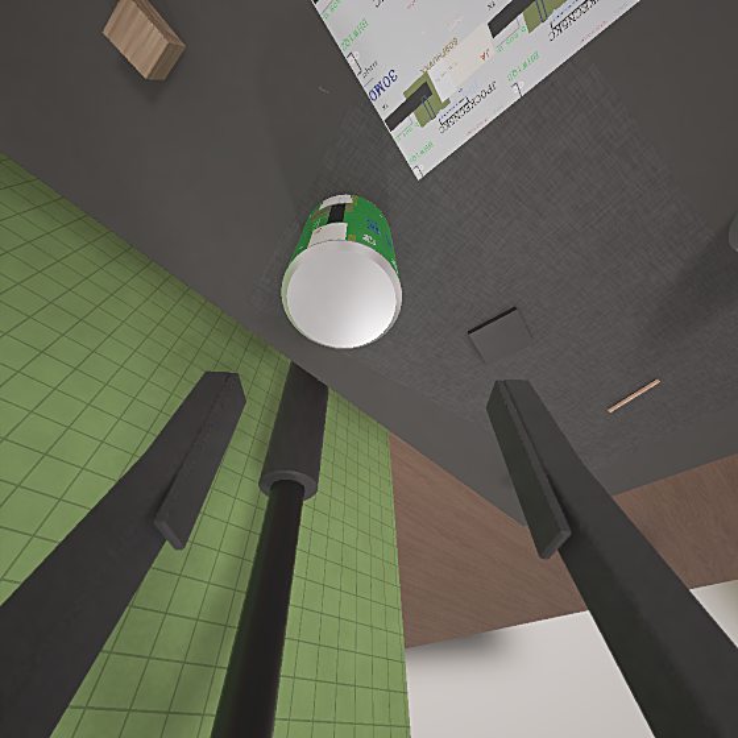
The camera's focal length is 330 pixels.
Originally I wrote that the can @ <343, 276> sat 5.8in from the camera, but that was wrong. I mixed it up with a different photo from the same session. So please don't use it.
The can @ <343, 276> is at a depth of 7.5in.
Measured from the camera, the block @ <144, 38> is 7.4in away.
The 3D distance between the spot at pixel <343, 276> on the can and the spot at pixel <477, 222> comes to 6.1in.
